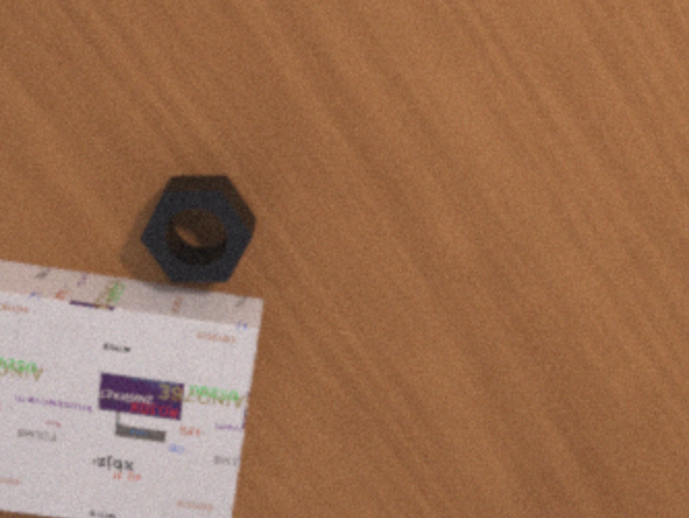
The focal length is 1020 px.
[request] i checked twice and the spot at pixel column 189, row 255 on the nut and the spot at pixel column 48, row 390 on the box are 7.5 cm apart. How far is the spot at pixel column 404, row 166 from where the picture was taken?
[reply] 38.8 cm
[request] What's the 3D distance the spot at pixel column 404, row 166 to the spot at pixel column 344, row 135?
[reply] 2.6 cm
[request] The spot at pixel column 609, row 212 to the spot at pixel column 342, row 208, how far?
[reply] 10.4 cm
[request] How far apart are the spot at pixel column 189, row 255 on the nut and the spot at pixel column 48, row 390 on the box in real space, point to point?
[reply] 7.5 cm
